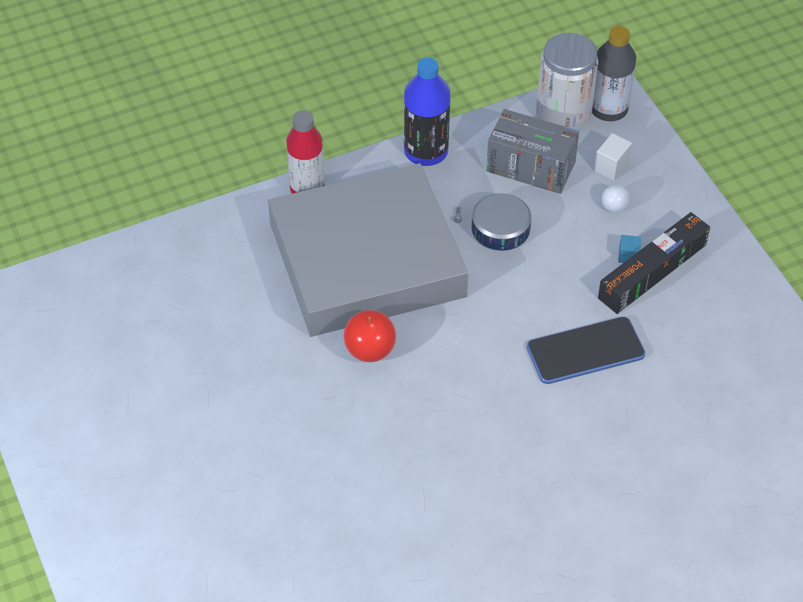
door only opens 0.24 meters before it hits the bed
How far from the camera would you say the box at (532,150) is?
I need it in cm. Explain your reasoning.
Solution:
Real span ~ 13.0 cm
Edge pixels: (489, 138), (574, 163)
Span in pixels = sqrt((574 - 489)**2 + (163 - 138)**2) = 89 px
Focal length ~ 1710 px
Depth = focal length * real span / span in pixels = 1710 * 13.0 / 89 = 249.8 cm
